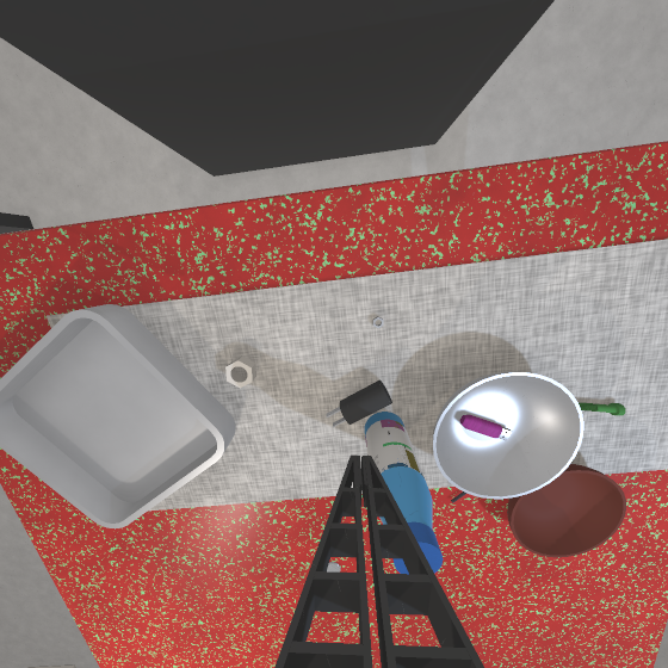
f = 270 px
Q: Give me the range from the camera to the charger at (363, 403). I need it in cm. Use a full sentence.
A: The z-distance from the camera to the charger at (363, 403) is 26cm.
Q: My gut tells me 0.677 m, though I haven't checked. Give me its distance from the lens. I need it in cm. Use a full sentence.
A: The charger at (363, 403) is at a depth of 26cm.
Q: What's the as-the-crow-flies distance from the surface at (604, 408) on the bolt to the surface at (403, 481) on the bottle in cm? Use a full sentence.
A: Measured point to point, the surface at (604, 408) on the bolt and the surface at (403, 481) on the bottle are 23.4cm apart.
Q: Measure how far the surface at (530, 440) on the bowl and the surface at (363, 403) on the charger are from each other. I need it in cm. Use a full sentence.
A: As the crow flies, the surface at (530, 440) on the bowl to the surface at (363, 403) on the charger is 18.2cm.
